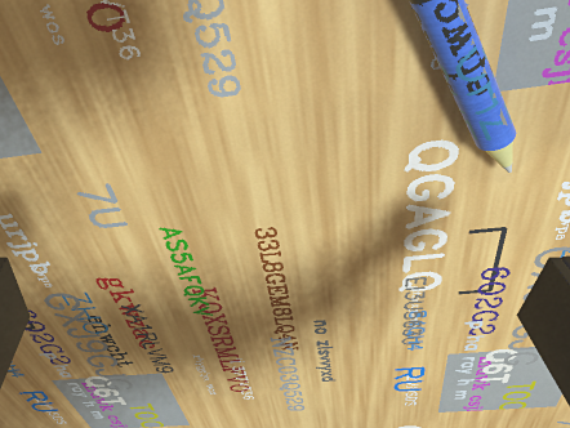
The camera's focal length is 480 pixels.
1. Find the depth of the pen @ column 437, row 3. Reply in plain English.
The camera is 9.5 cm from the pen @ column 437, row 3.
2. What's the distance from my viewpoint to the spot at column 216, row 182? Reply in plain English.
Close to 13.6 cm.
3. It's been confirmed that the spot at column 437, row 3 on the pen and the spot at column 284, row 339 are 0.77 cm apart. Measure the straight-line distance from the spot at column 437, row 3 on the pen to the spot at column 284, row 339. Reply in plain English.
I think there's been a mix-up: it looks like 13.7 cm, not 0.77 cm.
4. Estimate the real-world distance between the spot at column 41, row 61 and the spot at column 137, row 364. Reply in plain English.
They're about 13.8 cm apart.
